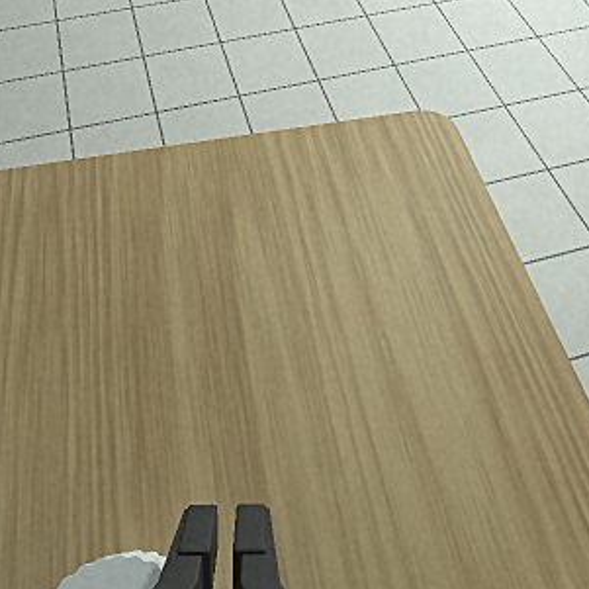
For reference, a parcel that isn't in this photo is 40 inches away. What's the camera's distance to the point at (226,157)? 9.2 inches
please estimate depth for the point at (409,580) 6.2 inches
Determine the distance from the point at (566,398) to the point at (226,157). 7.2 inches
